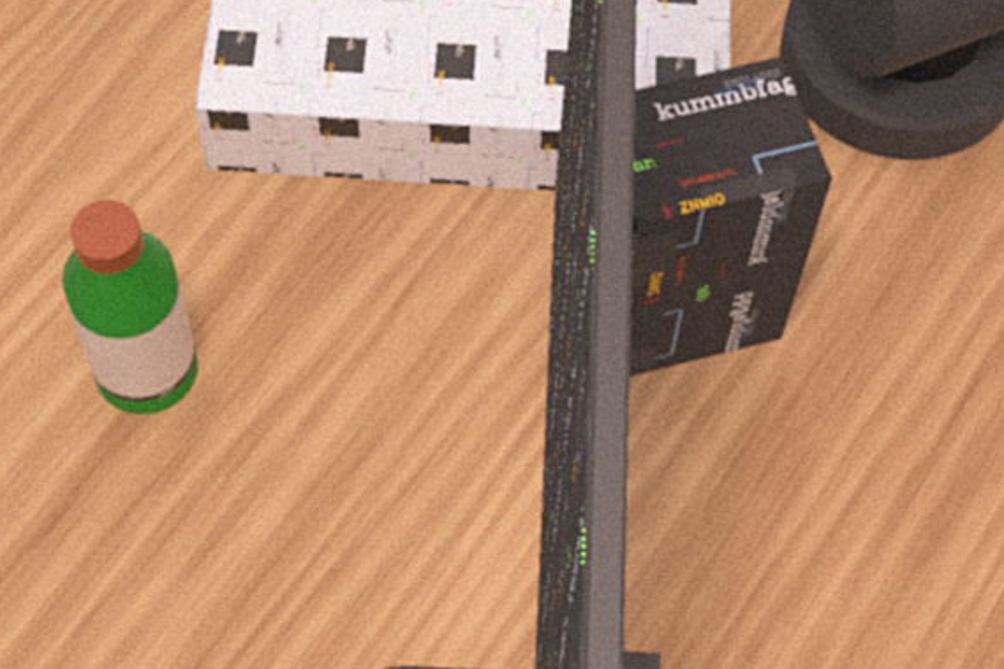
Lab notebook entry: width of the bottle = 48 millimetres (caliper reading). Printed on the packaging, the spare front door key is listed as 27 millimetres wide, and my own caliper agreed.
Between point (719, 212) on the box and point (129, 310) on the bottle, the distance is 261 millimetres.
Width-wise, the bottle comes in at 48 millimetres.
